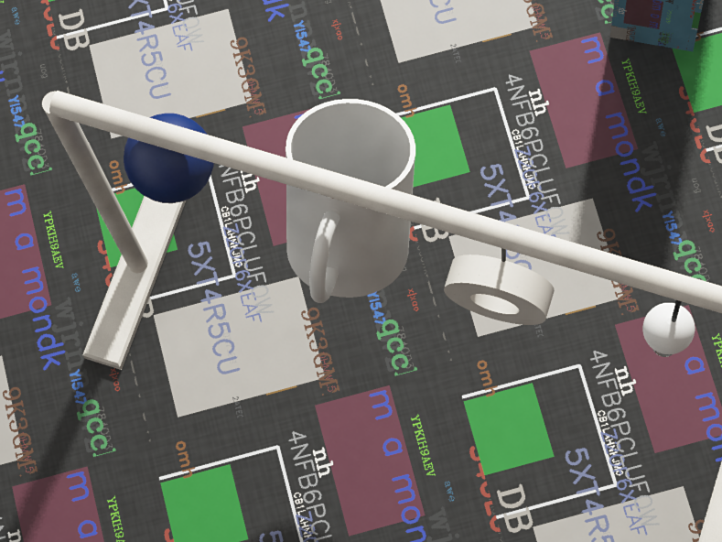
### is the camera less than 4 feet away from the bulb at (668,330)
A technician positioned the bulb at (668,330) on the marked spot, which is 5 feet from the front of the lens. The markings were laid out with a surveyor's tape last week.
no

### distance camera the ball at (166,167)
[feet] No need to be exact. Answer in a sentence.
The depth is 5 feet.

